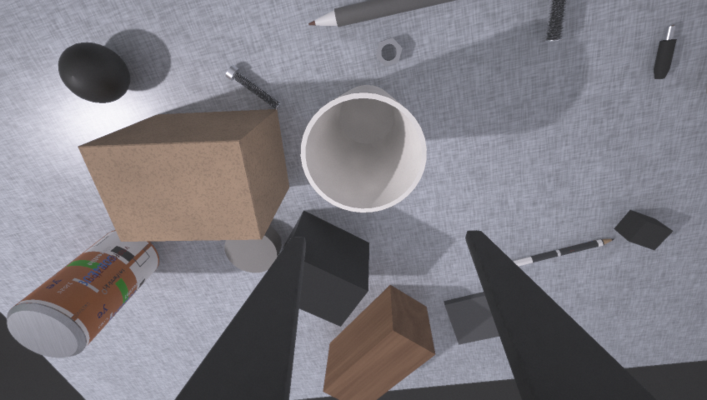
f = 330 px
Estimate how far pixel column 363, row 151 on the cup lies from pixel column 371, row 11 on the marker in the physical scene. Around 11 centimeters.
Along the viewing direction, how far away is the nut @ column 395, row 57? Around 27.2 centimeters.
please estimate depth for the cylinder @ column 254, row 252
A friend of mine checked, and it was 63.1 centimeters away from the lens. 63.1 centimeters.
